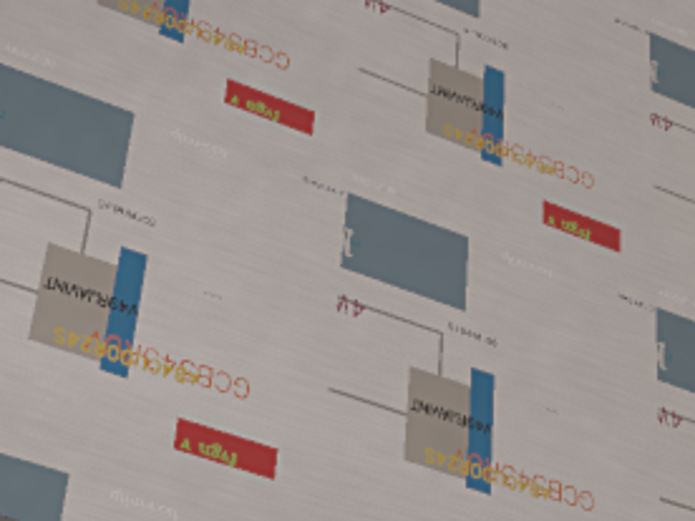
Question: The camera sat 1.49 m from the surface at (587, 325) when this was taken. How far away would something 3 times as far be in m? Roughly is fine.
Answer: 4.47 m.

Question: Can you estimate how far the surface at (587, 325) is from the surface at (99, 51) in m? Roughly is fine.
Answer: 0.52 m.

